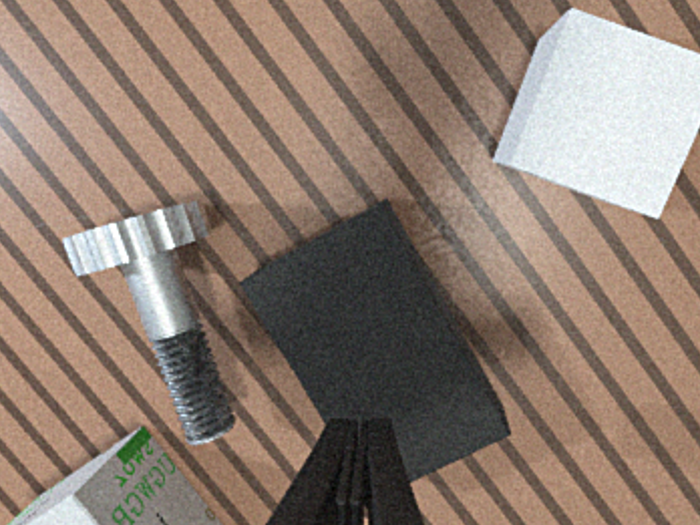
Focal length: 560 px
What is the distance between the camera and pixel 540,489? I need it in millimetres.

roughly 234 mm

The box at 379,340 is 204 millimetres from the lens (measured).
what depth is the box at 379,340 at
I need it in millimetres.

204 mm

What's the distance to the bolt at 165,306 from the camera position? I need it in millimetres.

roughly 204 mm

